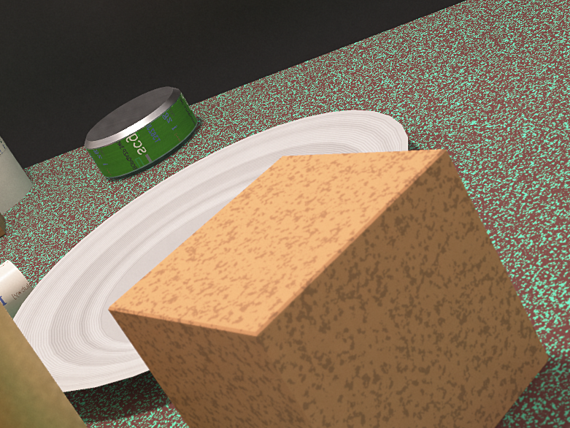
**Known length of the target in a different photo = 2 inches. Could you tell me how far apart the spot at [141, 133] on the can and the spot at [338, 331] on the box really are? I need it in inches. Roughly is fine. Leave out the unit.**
20

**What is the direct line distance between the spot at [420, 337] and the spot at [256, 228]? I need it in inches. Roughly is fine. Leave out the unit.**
3

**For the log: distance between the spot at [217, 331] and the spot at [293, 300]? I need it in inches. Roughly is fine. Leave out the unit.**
1

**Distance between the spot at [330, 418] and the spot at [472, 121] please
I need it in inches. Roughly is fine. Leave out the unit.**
12

